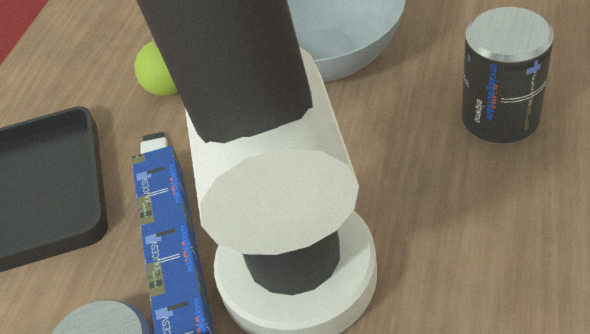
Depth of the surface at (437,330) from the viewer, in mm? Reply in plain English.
565 millimetres or so.
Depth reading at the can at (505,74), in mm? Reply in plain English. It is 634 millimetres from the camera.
The camera is 634 millimetres from the can at (505,74).
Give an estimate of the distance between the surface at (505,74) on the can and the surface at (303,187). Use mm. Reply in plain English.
268 millimetres
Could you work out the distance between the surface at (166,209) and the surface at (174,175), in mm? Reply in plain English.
It comes to 40 millimetres.
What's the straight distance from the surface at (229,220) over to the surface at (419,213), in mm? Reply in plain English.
251 millimetres
